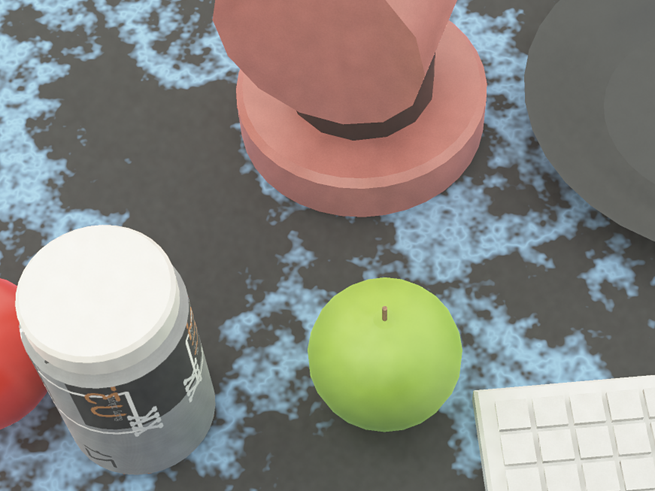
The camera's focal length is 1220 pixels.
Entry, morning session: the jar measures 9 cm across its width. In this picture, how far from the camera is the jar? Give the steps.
Physical span = 9.0 cm (given)
Endpoints: (46, 389), (191, 310)
Span in the image = sqrt((191 - 46)^2 + (389 - 310)^2) = 165 px
Distance from the camera = focal length * physical span / span in the image = 1220 * 9.0 / 165 = 66.5 cm
